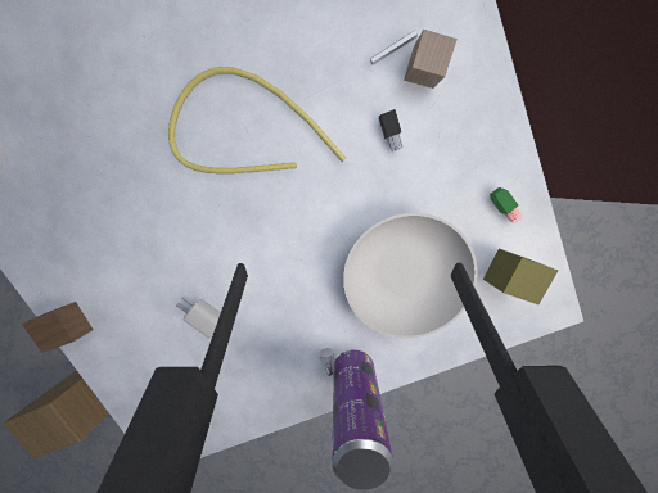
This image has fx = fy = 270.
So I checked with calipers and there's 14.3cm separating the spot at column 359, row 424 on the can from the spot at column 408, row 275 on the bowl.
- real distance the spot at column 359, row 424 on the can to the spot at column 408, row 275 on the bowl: 14.3cm.
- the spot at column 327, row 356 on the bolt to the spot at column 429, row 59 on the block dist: 29.2cm.
